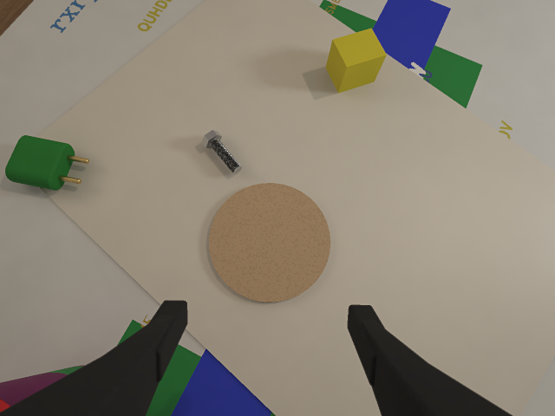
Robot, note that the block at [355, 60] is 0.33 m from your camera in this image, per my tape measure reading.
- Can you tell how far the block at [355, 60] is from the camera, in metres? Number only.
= 0.33
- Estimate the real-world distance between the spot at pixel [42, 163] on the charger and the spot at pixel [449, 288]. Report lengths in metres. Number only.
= 0.358
